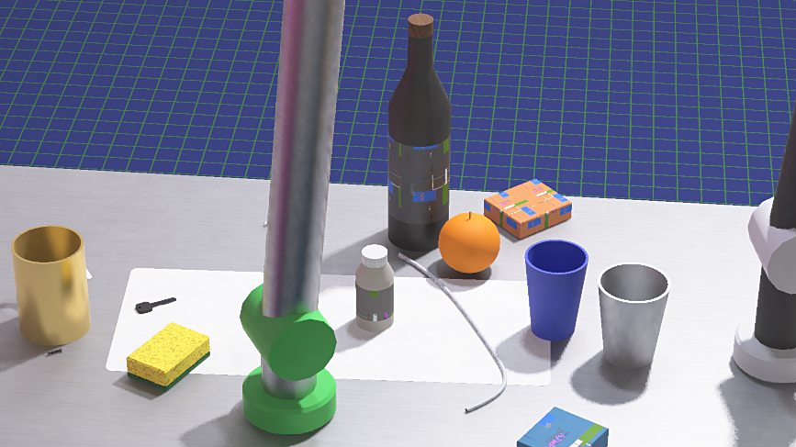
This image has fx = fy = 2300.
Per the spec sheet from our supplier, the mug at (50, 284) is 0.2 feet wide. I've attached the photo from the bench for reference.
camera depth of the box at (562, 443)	6.3 feet
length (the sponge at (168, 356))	0.2 feet
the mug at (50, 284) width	0.2 feet
